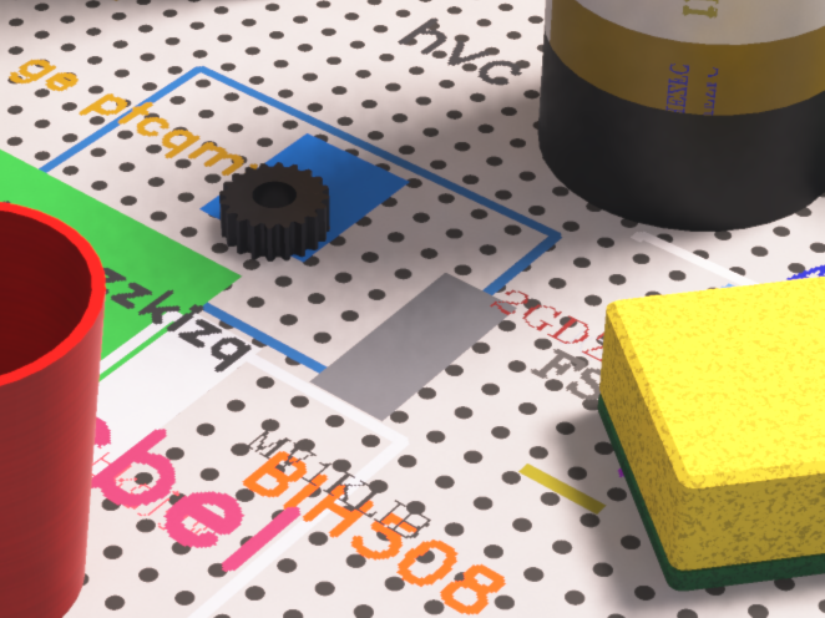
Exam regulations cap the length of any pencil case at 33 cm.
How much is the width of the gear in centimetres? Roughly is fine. 3
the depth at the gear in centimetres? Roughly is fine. 66
